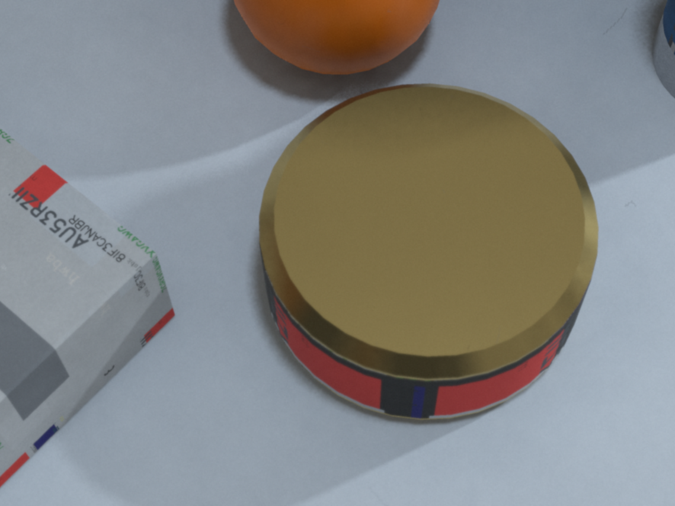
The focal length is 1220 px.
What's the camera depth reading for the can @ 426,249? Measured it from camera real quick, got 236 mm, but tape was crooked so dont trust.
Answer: 297 mm
